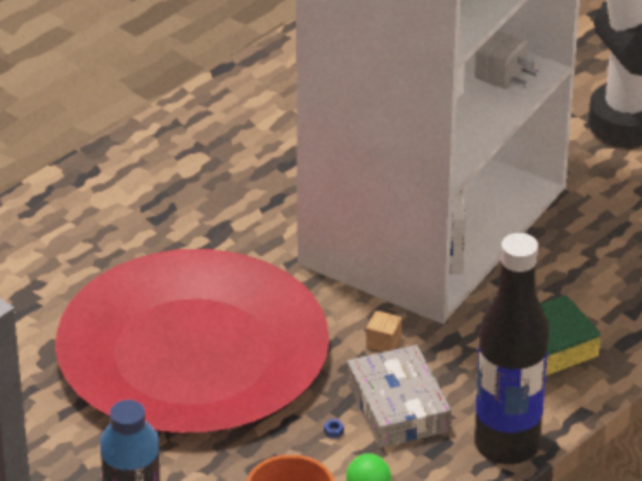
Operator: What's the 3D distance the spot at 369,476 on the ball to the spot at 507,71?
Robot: roughly 0.44 metres
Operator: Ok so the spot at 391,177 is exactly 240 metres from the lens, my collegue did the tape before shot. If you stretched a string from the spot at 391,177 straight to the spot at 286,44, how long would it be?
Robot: roughly 0.46 metres
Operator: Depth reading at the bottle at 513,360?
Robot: roughly 2.36 metres
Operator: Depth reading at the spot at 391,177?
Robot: 240 metres can't be right. It looks like about 2.51 metres.
